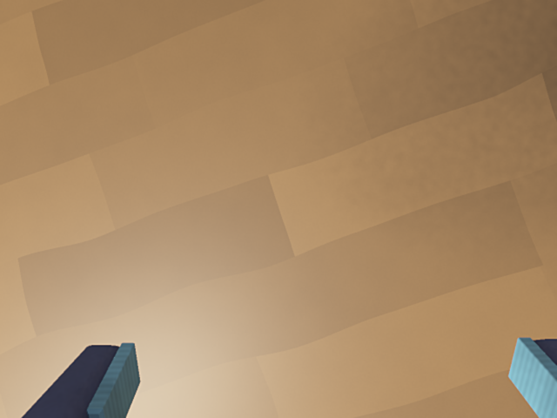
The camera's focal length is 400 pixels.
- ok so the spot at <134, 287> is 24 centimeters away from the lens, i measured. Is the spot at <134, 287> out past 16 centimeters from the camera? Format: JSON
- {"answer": true}
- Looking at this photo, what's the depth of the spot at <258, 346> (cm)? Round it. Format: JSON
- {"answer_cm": 23}
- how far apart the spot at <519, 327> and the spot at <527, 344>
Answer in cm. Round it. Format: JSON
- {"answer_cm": 16}
